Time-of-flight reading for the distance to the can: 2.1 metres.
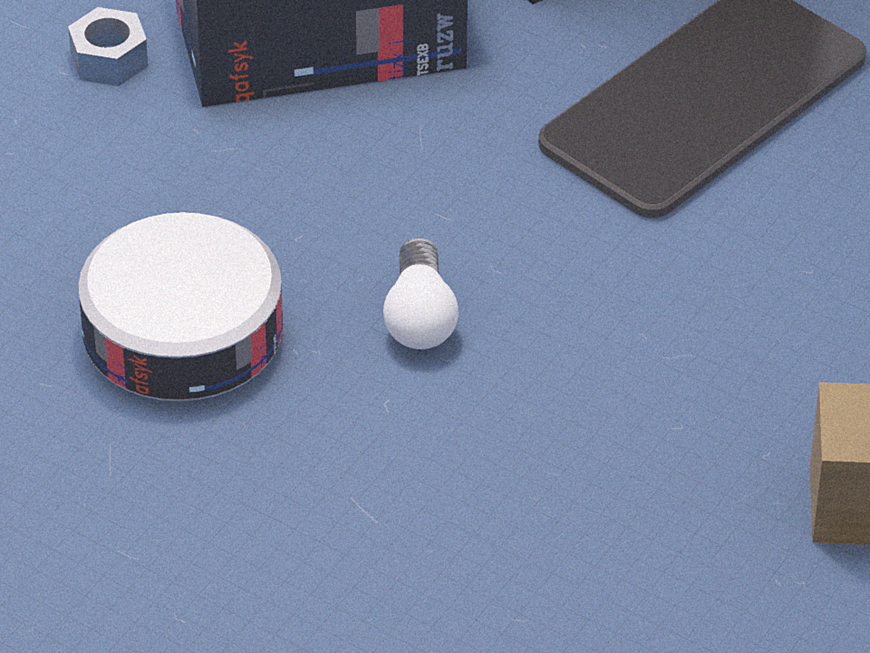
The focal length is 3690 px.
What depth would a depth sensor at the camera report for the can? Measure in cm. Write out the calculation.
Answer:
Depth ~ 210.0 cm (given)
So the depth is 210.0 cm.
